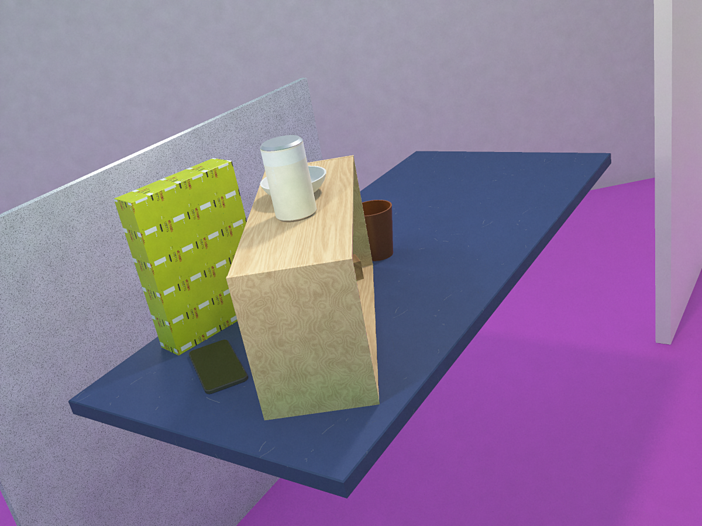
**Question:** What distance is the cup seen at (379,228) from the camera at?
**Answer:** around 1520 mm

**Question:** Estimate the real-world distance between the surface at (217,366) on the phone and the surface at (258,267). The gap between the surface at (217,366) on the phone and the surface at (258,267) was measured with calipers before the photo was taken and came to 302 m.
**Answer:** I think there's been a mix-up: it looks like 302 mm, not 302 m.

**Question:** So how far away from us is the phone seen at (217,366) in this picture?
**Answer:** around 1267 mm

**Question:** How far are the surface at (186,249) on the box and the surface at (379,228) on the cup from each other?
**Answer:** around 404 mm

